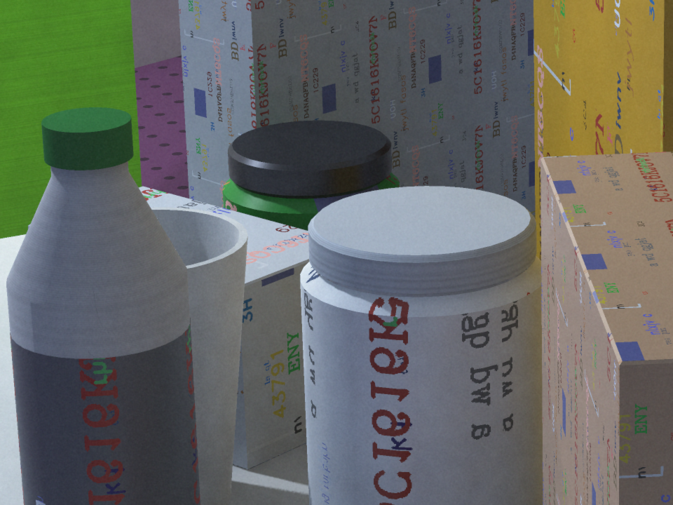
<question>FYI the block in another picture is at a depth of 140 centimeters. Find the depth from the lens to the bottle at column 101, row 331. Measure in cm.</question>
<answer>84.2</answer>
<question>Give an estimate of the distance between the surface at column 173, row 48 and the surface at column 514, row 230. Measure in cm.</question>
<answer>360.6</answer>
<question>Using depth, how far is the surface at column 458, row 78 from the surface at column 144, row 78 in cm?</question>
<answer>310.8</answer>
